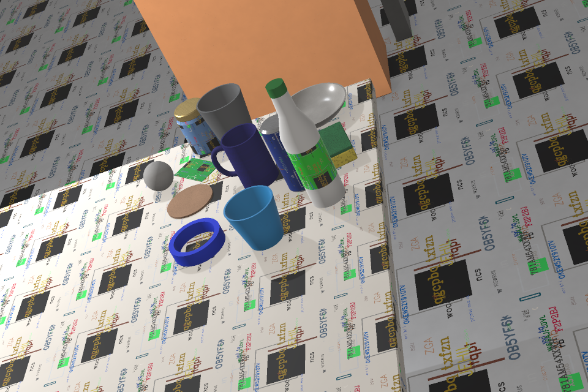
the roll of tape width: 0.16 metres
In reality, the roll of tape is 0.16 metres wide.
